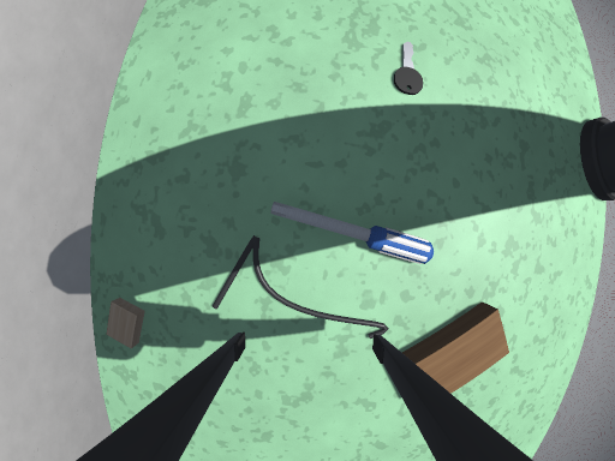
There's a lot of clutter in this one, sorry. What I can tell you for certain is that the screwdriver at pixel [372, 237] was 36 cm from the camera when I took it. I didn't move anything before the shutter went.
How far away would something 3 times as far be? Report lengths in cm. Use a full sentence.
That would be 108 cm.
